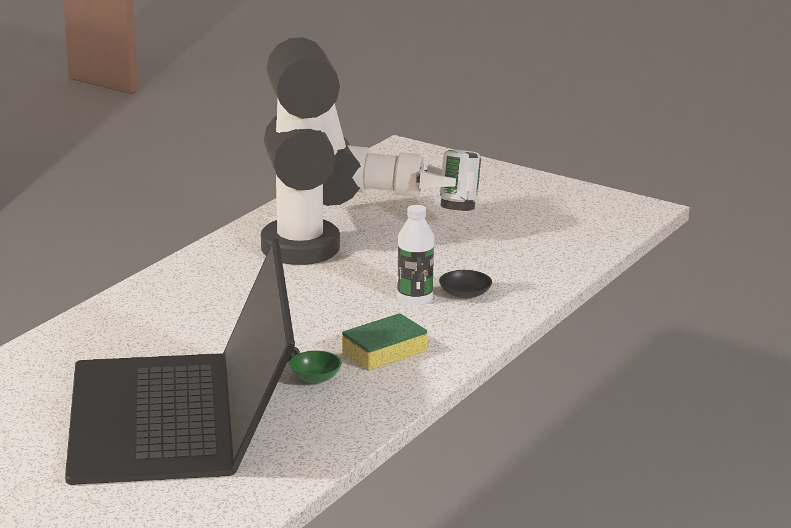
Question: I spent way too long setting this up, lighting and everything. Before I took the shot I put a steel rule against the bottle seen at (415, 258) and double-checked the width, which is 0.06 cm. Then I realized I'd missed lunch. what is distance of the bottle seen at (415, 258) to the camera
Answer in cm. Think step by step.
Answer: 0.06 cm can't be right, so I'll go by the picture.
Physical size ≈ 5.8 cm
Edges: (398, 254), (433, 255)
Apparent size = sqrt((433 - 398)^2 + (255 - 254)^2) = 35 px
Focal length ≈ 1730 px
Depth = focal length * physical size / apparent size = 1730 * 5.8 / 35 = 286.7 cm
